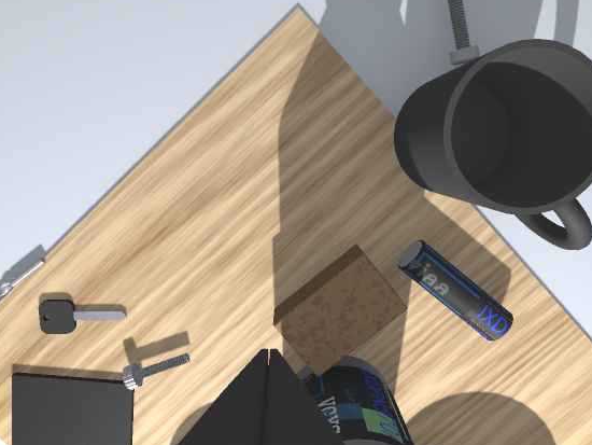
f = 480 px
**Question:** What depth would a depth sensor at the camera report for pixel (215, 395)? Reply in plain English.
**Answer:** I'd say 300 mm.

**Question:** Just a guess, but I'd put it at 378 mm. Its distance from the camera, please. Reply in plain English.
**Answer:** The depth is 300 mm.

